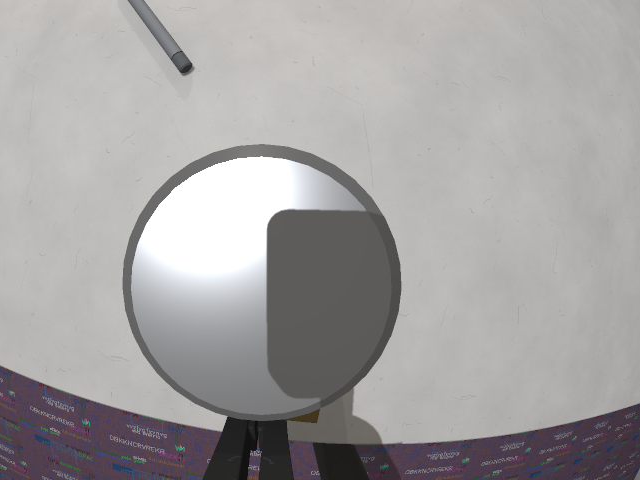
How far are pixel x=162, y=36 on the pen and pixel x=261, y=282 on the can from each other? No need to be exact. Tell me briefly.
That's roughly 0.19 m.
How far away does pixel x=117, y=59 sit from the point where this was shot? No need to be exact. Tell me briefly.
It's 0.18 m away.
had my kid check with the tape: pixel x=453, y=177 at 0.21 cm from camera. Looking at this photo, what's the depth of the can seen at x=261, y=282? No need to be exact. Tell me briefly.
The camera is 0.07 m from the can seen at x=261, y=282.
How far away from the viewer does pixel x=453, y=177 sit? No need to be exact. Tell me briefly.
About 0.21 m, going by the photo. Is 0.21 cm a typo?
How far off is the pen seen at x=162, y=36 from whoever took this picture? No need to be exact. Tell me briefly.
0.17 m or so.
